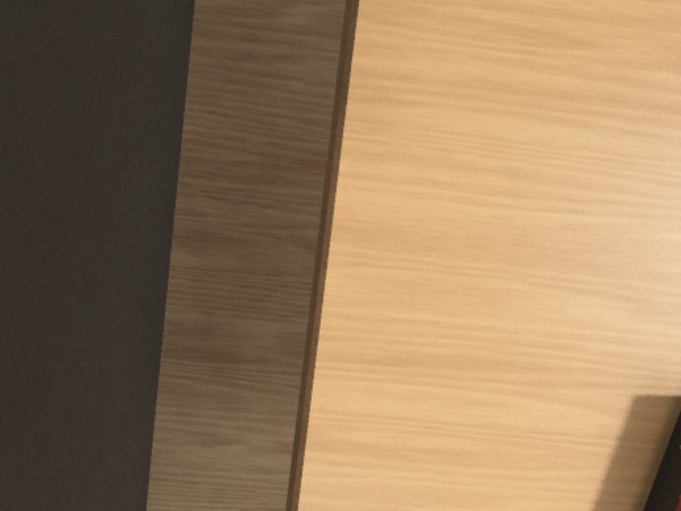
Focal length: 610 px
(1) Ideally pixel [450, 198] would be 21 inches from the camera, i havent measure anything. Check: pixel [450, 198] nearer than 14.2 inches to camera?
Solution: yep
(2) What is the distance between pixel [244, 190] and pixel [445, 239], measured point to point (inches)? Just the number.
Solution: 36.4
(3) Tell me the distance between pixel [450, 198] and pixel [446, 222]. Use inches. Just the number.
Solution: 0.3
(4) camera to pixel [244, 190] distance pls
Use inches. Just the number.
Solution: 43.1
